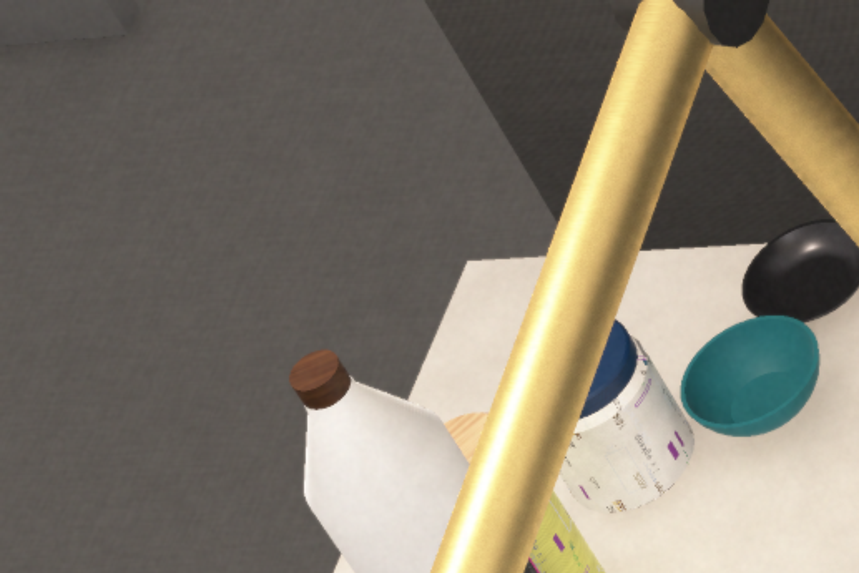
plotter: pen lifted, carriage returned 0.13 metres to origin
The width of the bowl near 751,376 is 0.09 metres.
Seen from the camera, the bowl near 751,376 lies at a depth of 3.14 metres.
